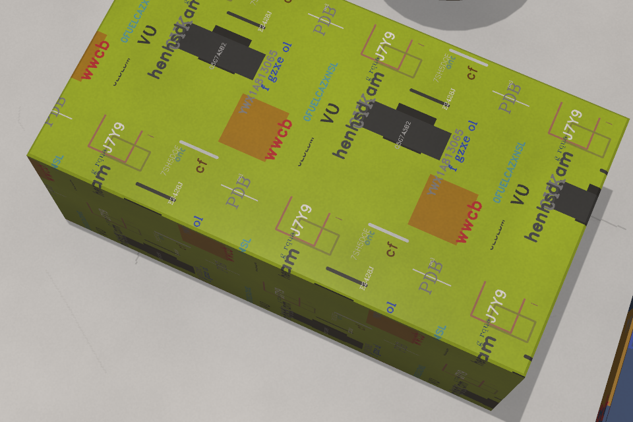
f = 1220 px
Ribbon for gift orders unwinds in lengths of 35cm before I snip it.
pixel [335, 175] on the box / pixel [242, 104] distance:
4cm.
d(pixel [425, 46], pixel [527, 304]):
9cm.
